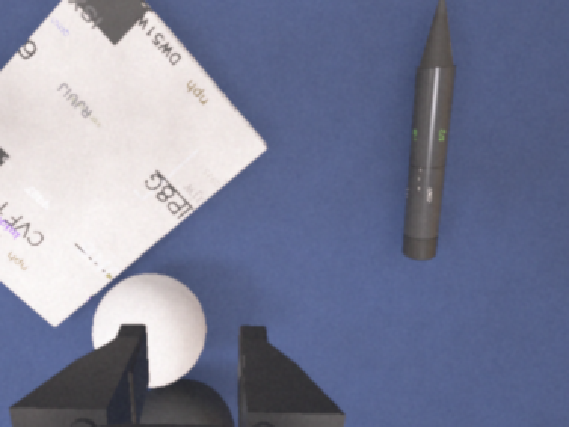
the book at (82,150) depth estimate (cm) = 26
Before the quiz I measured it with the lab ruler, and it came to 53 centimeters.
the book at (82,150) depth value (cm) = 53
